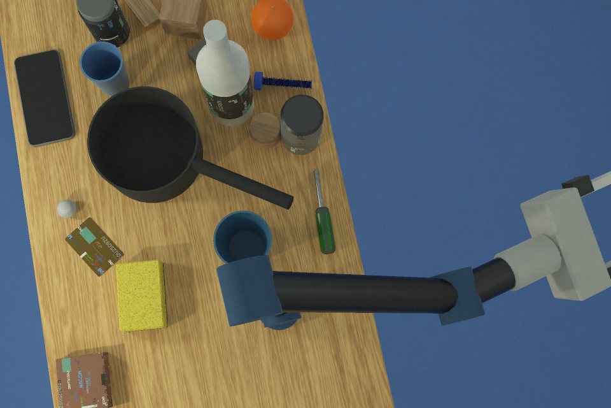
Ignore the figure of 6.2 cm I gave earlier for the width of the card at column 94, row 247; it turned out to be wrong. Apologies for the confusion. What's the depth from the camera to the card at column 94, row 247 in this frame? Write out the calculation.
Real span: about 5.3 cm
Edges: (82, 257), (106, 235)
Apparent span = sqrt((106 - 82)^2 + (257 - 235)^2) = 33 px
Focal length: about 740 px
Distance from the camera = focal length * real span / apparent span = 740 * 5.3 / 33 = 118.8 cm
